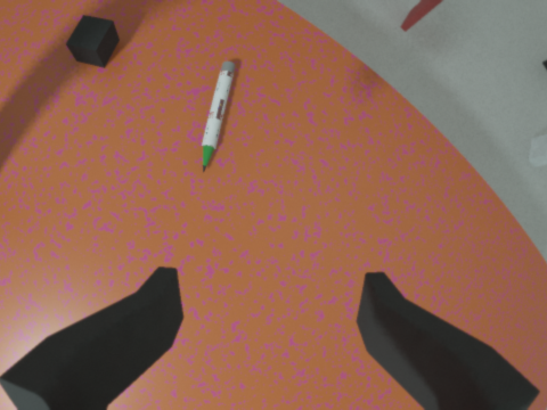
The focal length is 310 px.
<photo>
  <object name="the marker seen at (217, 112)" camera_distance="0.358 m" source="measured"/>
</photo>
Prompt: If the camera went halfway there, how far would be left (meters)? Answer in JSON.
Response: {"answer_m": 0.179}

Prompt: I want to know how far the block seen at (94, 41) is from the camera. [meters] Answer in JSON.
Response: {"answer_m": 0.295}

